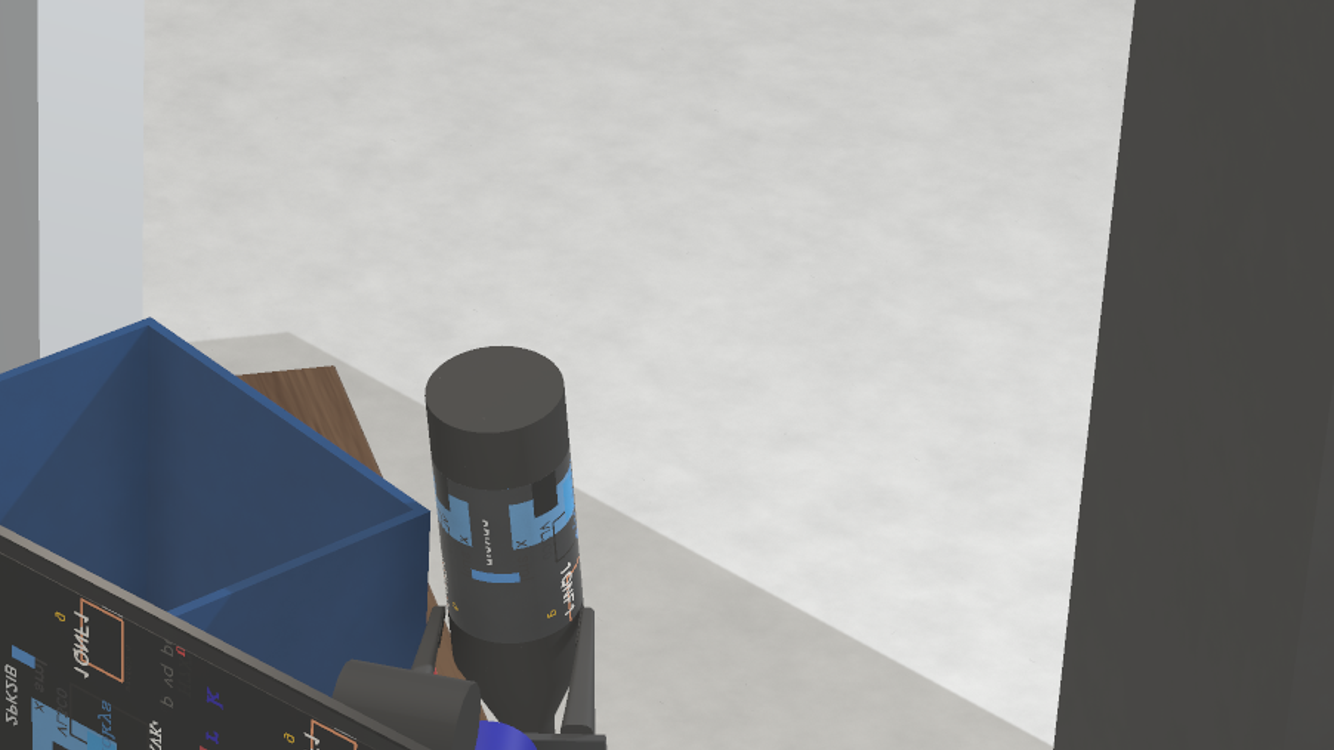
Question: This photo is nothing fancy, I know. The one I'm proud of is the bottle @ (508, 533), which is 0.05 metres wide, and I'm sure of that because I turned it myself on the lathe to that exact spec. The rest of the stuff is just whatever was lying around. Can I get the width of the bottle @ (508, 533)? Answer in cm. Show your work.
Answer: True span = 5.0 cm (as stated)
There's nothing to calculate: the width is 5.0 cm.
